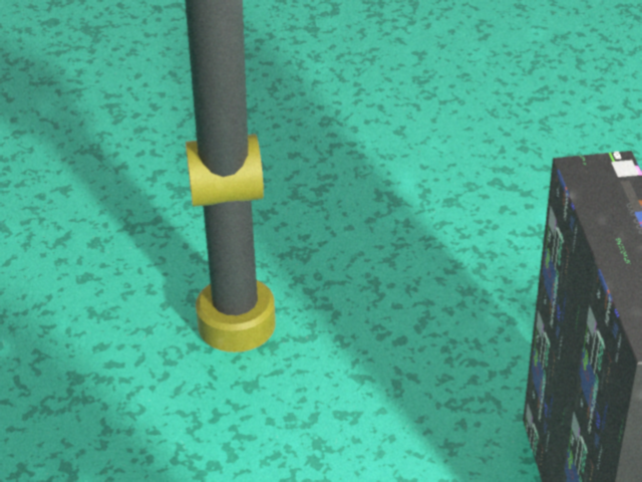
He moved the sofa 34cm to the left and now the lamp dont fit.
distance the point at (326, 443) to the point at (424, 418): 9cm.
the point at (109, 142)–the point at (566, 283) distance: 65cm.
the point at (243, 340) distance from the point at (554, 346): 31cm.
